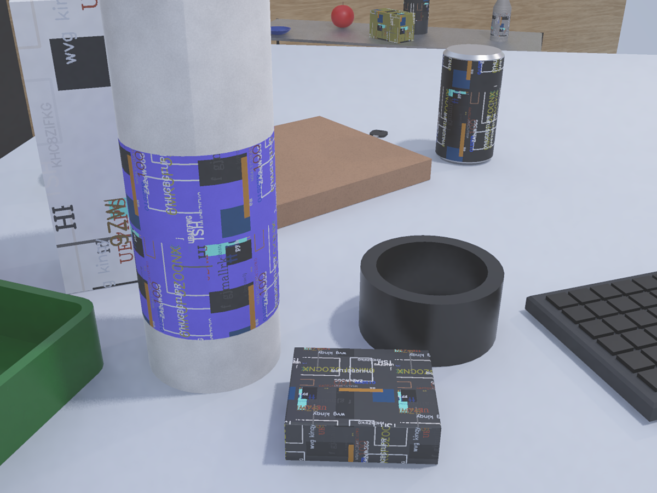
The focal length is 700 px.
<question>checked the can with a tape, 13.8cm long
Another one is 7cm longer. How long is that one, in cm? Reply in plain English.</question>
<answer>Going by the figure you gave, it's 20.8cm.</answer>
